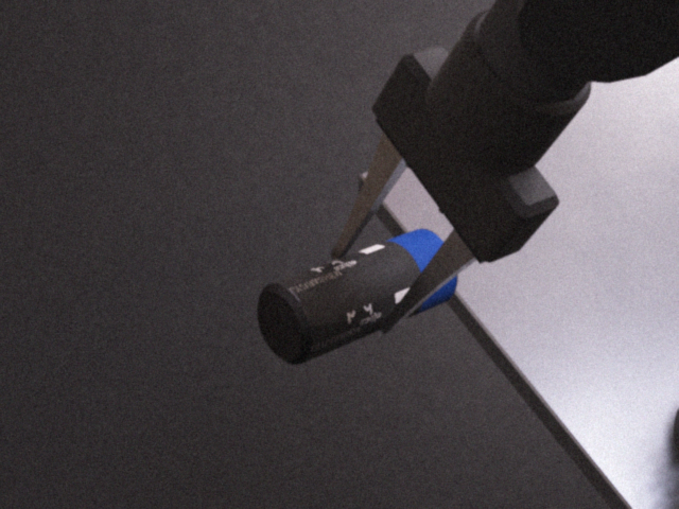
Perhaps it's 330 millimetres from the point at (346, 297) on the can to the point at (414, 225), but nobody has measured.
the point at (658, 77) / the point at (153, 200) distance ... 983 millimetres
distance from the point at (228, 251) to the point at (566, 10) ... 1352 millimetres
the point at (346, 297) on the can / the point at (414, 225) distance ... 281 millimetres
